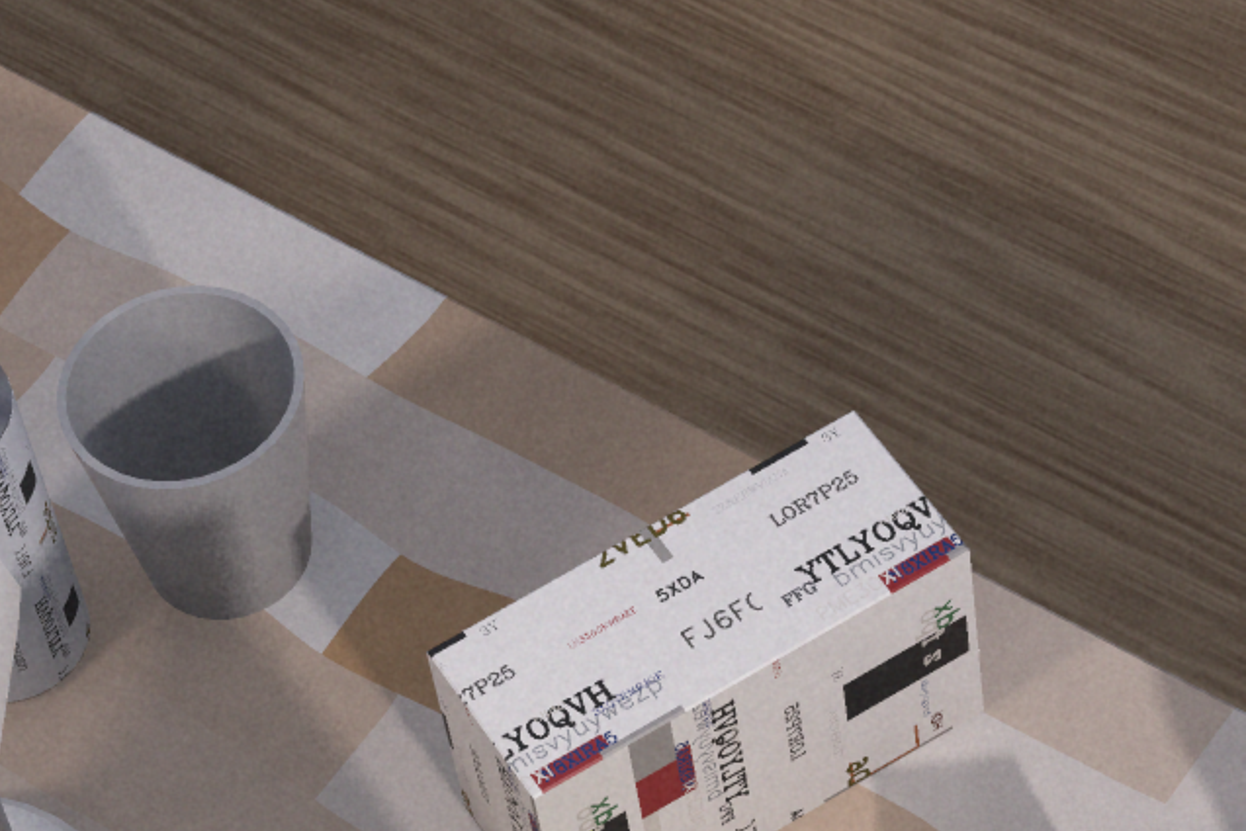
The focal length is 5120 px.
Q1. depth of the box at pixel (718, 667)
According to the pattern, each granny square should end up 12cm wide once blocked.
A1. 151cm

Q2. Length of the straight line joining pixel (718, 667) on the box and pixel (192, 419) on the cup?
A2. 23cm

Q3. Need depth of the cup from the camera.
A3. 167cm

